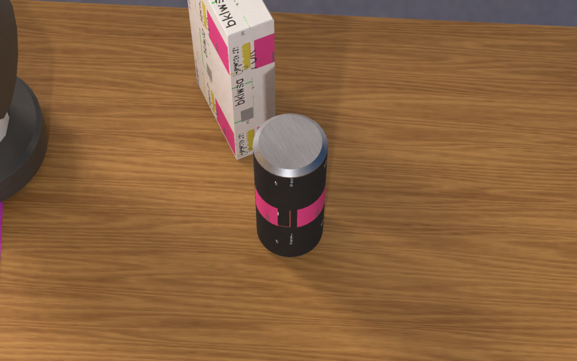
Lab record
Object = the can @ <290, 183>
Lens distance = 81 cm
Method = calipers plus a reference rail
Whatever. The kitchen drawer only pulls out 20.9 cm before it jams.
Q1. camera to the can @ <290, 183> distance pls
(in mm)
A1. 810 millimeters

